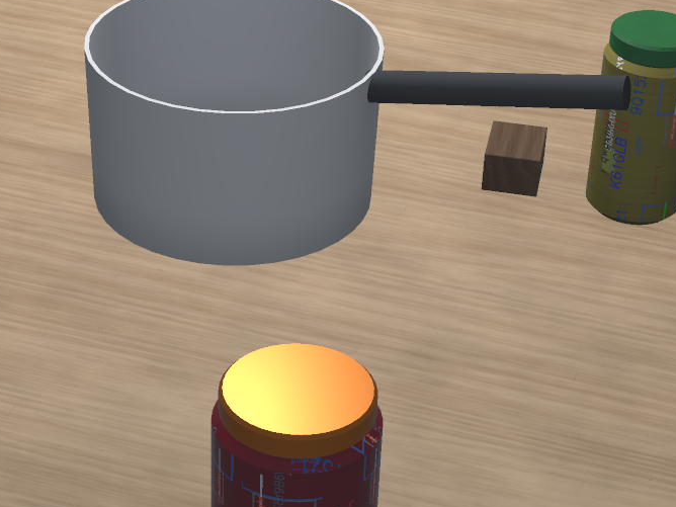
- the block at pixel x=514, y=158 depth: 130 centimeters
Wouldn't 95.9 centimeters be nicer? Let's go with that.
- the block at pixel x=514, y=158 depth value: 130 centimeters
